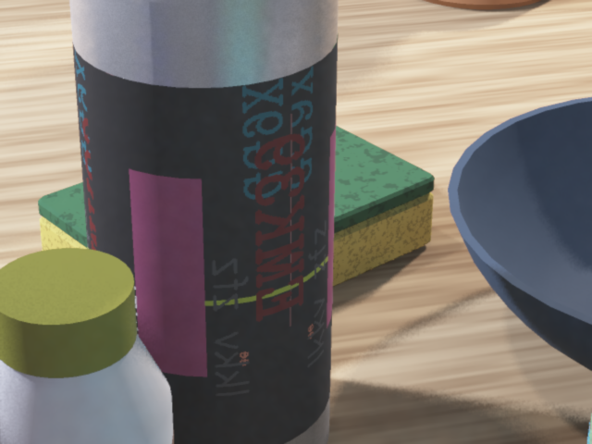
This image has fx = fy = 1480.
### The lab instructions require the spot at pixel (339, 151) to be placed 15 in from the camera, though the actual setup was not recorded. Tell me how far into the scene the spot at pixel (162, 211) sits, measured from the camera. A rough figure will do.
14 in.

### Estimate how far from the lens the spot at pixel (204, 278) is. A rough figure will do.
14 in.

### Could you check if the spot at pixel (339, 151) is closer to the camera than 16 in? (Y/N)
N.

